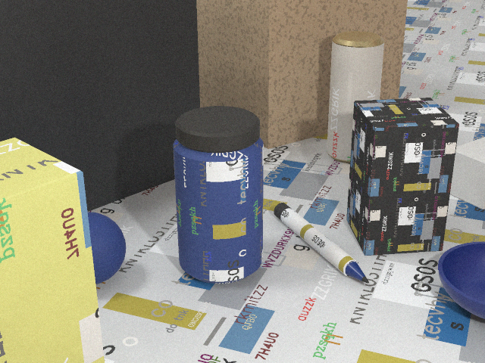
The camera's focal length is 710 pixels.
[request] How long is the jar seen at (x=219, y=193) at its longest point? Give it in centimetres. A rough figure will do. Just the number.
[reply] 14
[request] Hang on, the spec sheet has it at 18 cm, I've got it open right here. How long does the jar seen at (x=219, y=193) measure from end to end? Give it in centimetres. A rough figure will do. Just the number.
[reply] 18
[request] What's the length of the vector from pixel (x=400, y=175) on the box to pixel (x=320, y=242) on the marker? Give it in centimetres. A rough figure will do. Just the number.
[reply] 11
